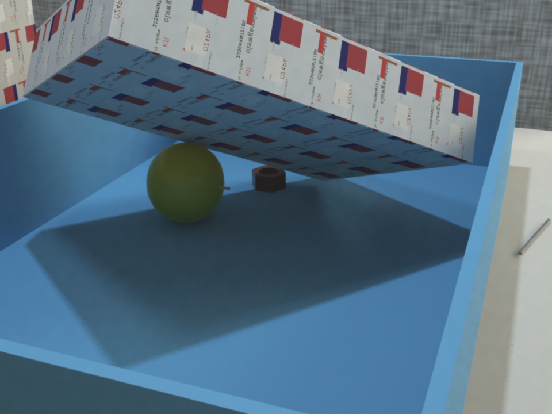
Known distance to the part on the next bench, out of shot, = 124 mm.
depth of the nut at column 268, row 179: 696 mm
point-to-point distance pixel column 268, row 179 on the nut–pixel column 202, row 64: 284 mm
